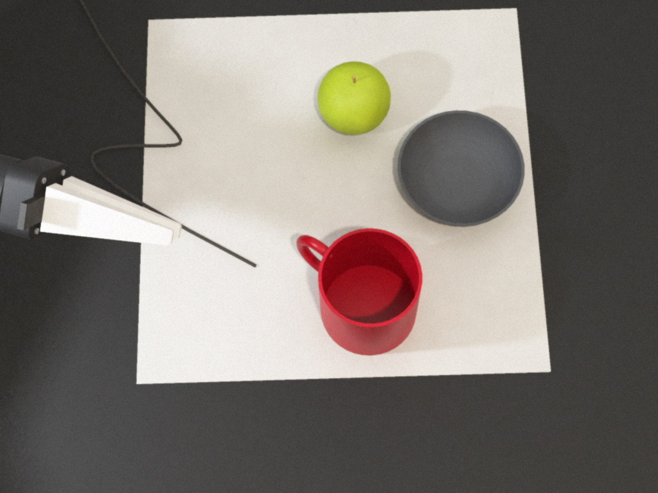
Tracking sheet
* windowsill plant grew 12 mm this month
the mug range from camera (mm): 1090
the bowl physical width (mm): 120
